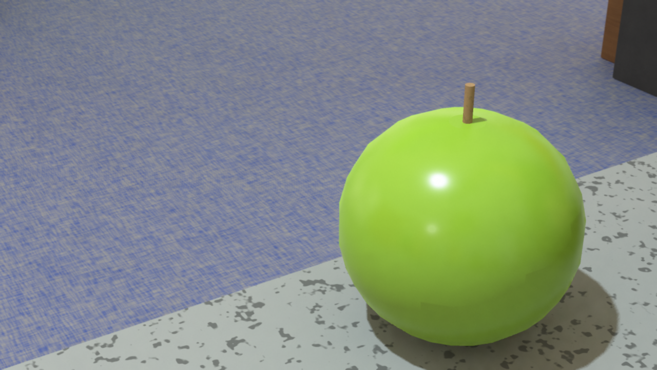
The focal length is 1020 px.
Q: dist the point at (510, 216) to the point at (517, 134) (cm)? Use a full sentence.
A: In the real scene, the point at (510, 216) and the point at (517, 134) are separated by 2.5 cm, point to point.
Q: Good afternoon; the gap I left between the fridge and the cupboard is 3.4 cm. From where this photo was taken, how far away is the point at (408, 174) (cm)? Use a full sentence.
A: The camera is separated from the point at (408, 174) by 25 cm.
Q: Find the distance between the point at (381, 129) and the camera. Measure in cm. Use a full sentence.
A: The range from the camera to the point at (381, 129) is 213.8 cm.
